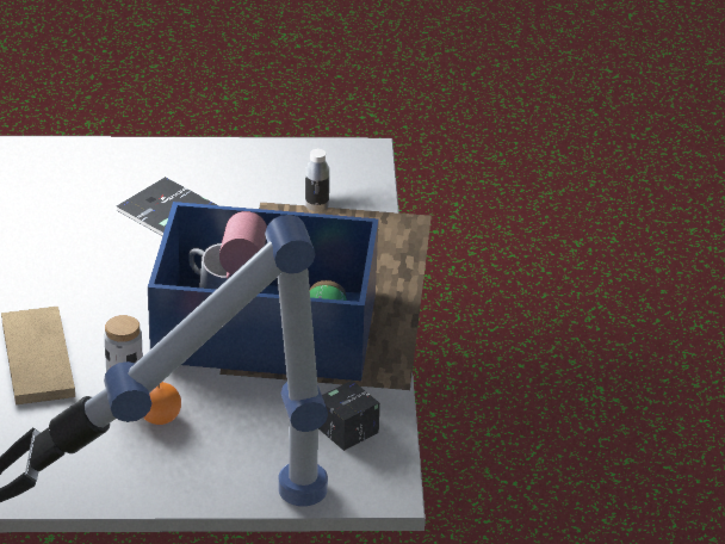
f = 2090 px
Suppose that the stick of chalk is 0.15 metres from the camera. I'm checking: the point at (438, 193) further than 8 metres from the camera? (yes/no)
No

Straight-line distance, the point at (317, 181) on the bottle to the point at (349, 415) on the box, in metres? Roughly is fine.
0.7

